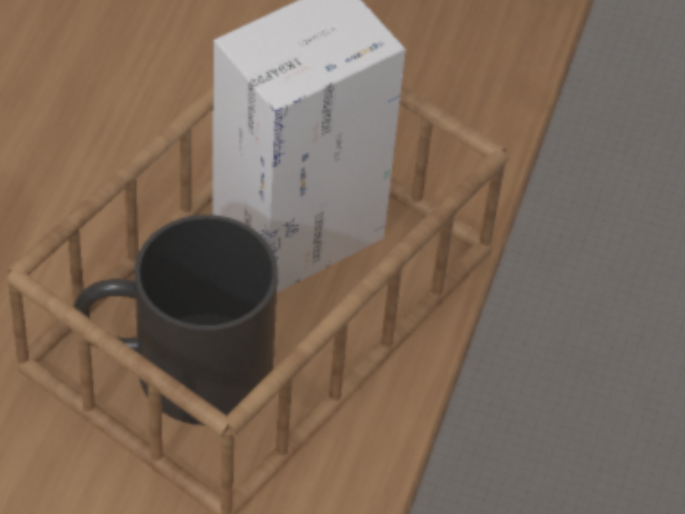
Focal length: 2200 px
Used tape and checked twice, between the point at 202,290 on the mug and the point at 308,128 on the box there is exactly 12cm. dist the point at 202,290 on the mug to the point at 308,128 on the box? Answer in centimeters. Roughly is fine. 12cm
